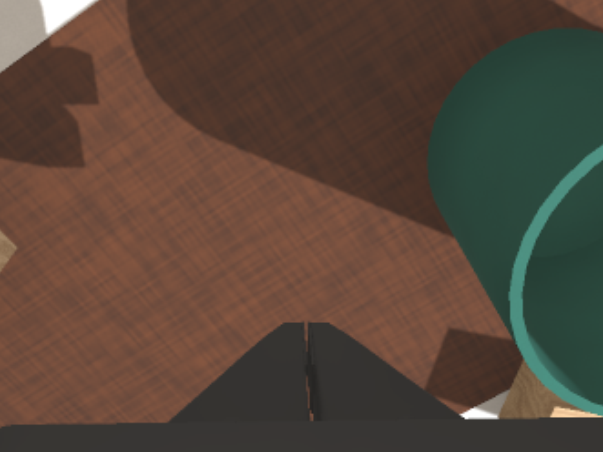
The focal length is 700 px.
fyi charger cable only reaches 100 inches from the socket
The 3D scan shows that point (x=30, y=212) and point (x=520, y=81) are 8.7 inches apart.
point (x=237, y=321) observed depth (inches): 14
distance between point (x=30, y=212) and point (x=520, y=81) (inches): 8.7
